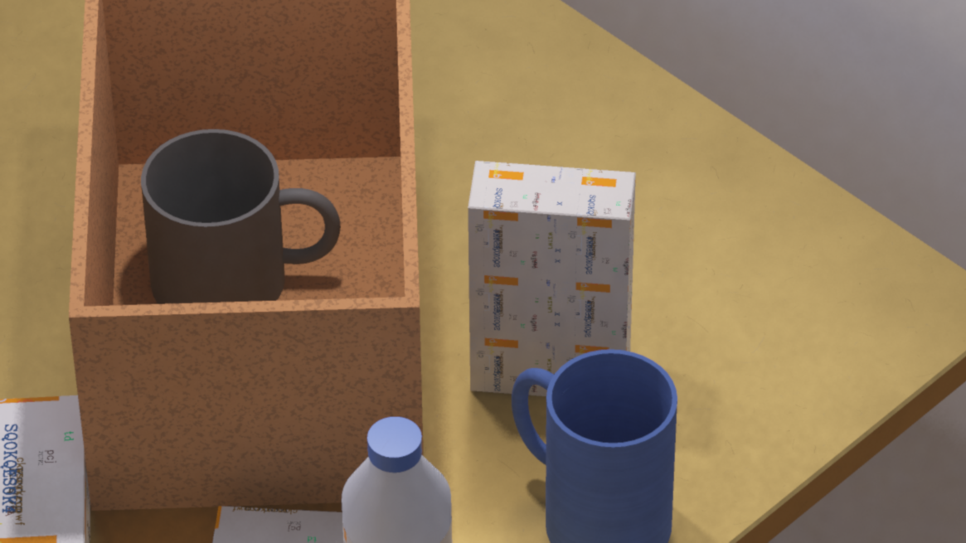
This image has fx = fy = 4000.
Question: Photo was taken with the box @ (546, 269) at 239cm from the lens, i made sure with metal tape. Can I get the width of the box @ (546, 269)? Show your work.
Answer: Depth ≈ 239.0 cm (your figure)
Endpoints: (468, 276), (632, 281)
Apparent size = sqrt((632 - 468)^2 + (281 - 276)^2) = 164 px
Physical size = depth * apparent size / focal length = 239.0 * 164 / 4000 = 9.8 cm
